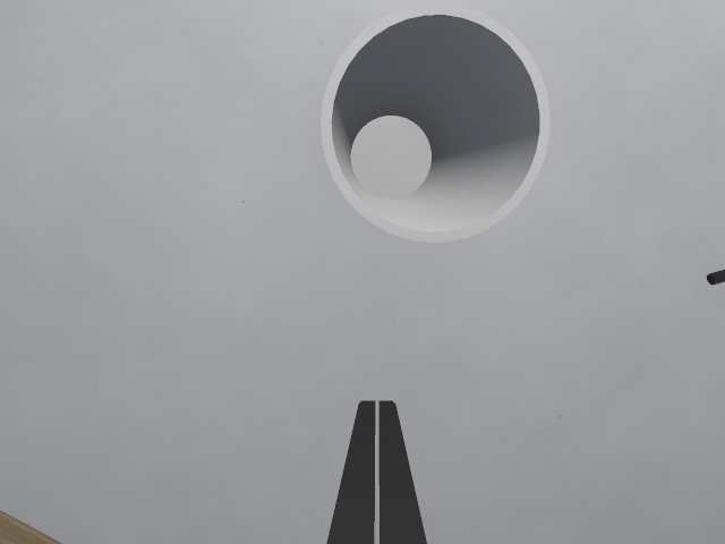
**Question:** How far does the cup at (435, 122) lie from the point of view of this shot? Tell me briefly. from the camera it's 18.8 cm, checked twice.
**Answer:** The stated value is 18.8 cm.

